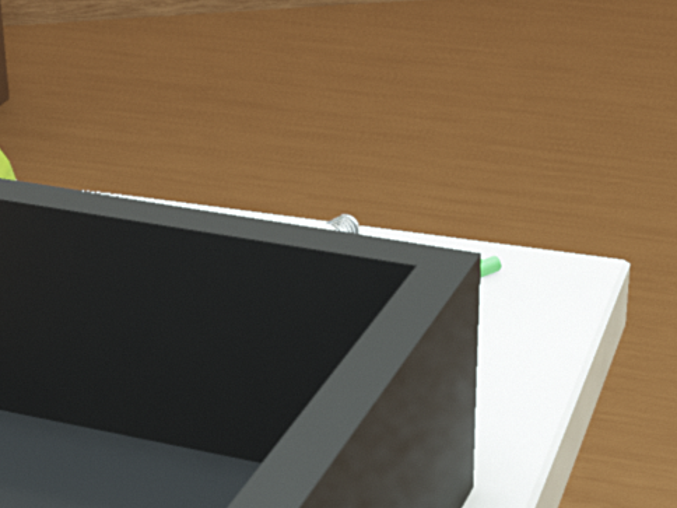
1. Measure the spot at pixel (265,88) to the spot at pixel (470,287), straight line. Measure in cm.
Approx. 306.3 cm.
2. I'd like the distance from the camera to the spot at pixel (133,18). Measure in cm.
Approx. 392.4 cm.
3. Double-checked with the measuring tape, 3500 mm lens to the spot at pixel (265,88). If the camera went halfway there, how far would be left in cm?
175 cm.
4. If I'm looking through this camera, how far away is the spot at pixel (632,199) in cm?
Approx. 297.9 cm.
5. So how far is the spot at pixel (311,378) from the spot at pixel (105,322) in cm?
Approx. 6.5 cm.
